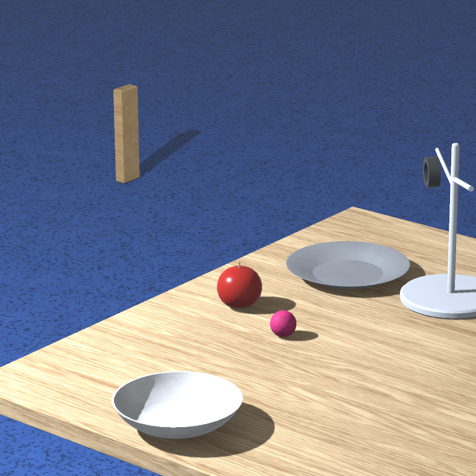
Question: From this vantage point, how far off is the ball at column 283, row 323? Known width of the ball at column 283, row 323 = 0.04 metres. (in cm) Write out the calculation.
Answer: True span: about 4.0 cm (from the question)
Edge pixels: (270, 323), (296, 323)
Apparent span = 296 - 270 = 26 px
Focal length: about 2040 px
Distance from the camera = focal length * true span / apparent span = 2040 * 4.0 / 26 = 313.8 cm
